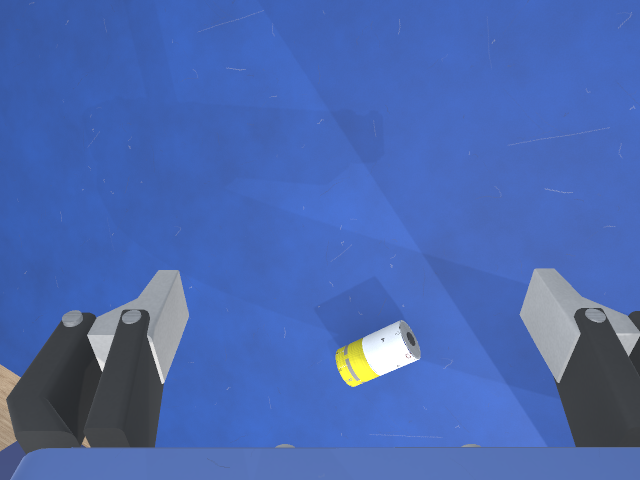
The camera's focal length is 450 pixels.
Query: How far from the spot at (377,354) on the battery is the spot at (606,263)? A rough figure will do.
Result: 7 inches
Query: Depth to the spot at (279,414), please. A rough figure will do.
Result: 17 inches
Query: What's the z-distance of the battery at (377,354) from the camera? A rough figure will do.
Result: 14 inches
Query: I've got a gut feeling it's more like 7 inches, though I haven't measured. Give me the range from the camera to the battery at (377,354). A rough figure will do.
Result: 14 inches
